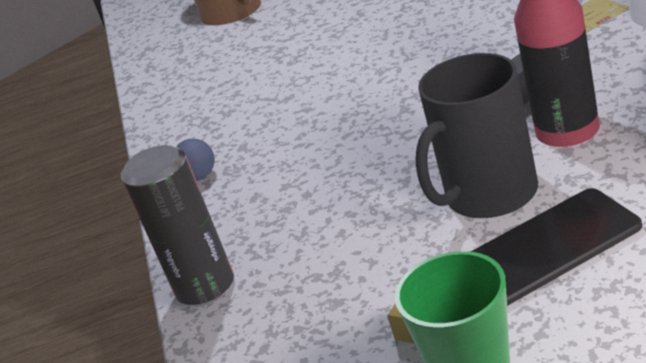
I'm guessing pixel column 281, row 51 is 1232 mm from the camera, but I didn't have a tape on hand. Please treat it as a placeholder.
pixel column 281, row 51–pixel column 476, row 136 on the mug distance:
475 mm
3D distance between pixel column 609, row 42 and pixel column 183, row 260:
506 mm
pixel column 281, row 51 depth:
1251 mm
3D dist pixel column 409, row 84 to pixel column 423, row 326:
489 mm
